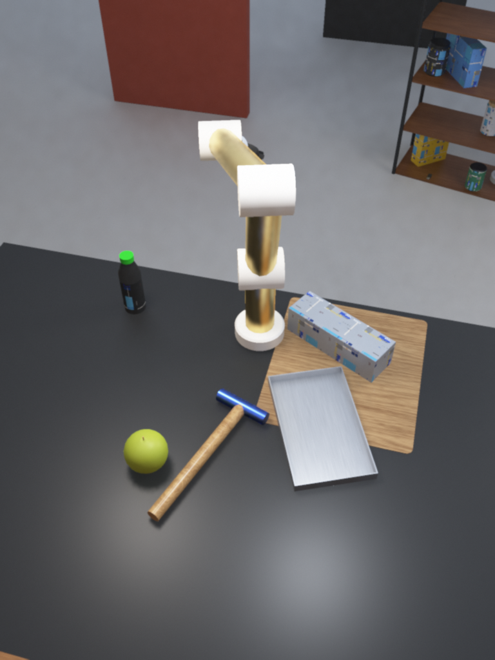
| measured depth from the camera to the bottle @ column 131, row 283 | 147.4 cm |
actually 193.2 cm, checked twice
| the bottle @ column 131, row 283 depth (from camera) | 193.2 cm |
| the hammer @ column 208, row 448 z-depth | 166.2 cm |
